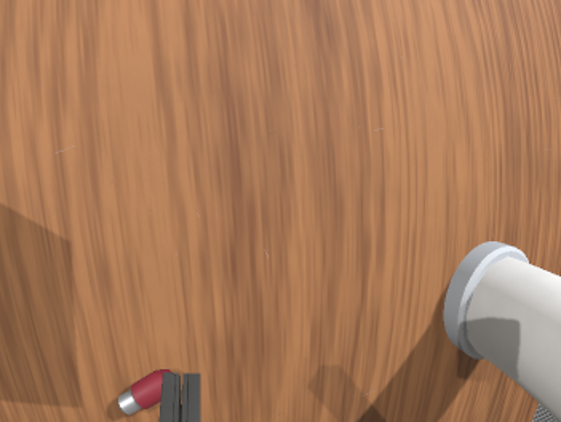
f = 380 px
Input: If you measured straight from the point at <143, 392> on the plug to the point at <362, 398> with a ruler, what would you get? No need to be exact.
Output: 0.16 m
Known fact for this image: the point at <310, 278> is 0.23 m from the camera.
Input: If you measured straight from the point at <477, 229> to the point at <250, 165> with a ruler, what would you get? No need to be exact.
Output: 0.18 m
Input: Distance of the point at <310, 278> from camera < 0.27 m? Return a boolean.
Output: true
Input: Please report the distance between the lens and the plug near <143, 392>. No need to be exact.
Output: 0.19 m
